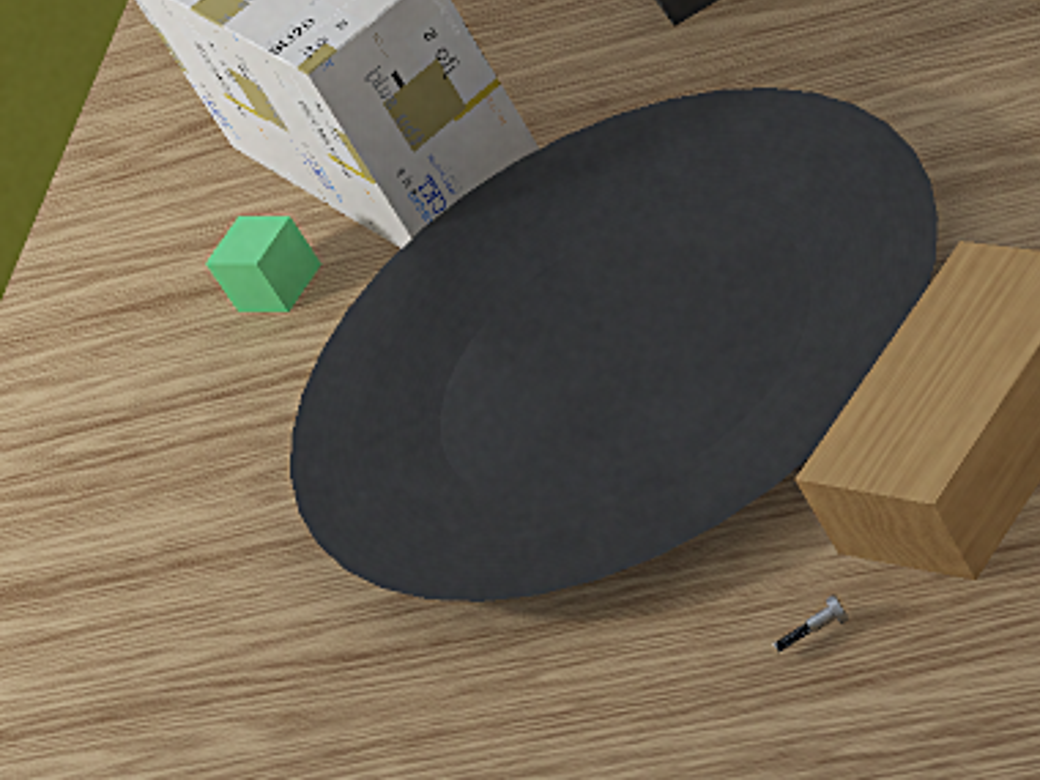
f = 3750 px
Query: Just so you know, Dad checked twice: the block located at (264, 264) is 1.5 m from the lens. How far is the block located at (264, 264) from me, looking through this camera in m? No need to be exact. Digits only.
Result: 1.5
